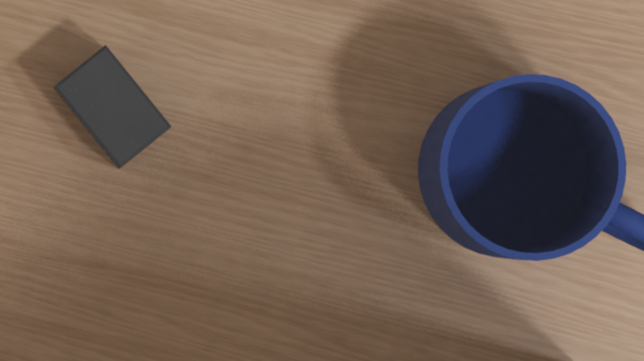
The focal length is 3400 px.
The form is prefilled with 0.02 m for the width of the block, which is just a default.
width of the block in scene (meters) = 0.03
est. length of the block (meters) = 0.04
